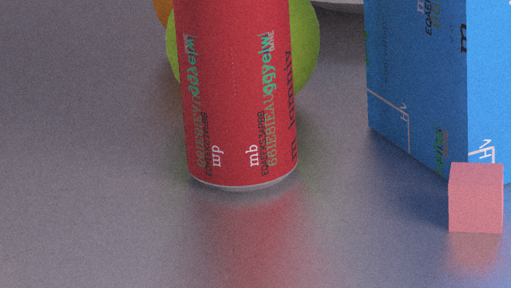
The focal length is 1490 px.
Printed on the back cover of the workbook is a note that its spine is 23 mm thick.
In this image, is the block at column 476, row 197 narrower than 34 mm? yes
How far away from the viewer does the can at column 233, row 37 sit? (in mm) It's roughly 664 mm from the lens.
